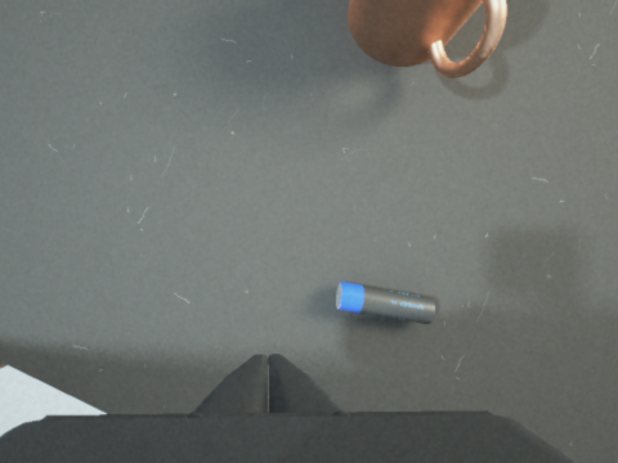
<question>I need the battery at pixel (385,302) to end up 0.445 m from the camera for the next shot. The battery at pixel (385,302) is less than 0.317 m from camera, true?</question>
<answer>Yep</answer>
